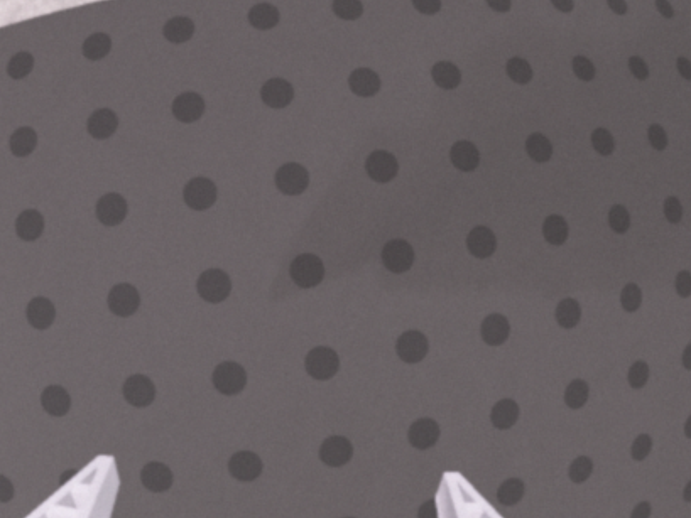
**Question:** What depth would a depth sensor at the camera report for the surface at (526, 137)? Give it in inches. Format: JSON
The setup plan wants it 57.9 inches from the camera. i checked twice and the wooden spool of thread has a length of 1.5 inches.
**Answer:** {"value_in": 7.9}

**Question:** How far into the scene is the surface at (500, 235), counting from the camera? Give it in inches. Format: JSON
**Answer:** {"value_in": 7.7}

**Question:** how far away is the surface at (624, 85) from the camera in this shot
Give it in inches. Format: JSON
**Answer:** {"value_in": 8.2}

